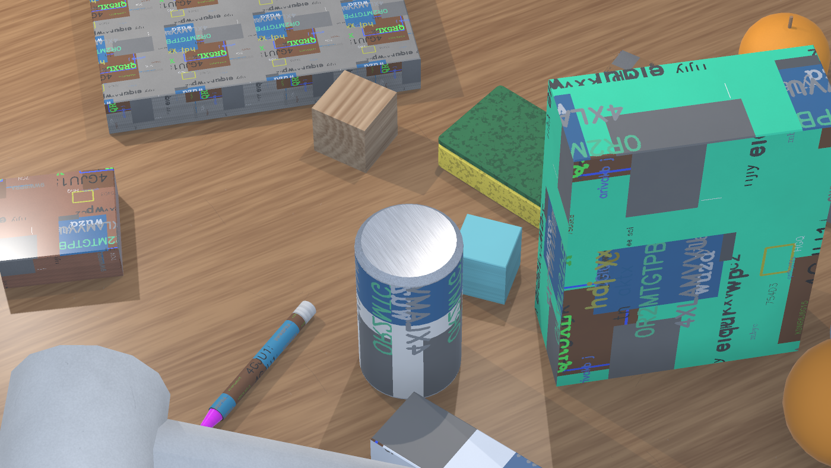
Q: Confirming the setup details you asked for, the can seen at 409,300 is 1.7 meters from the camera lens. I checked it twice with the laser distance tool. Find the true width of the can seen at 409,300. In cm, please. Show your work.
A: Depth ≈ 170.0 cm (as stated)
Edges: (357, 301), (462, 301)
Size in the image = 462 − 357 = 105 px
Focal length ≈ 2090 px
Physical size = depth × size in the image / focal length = 170.0 × 105 / 2090 = 8.5 cm
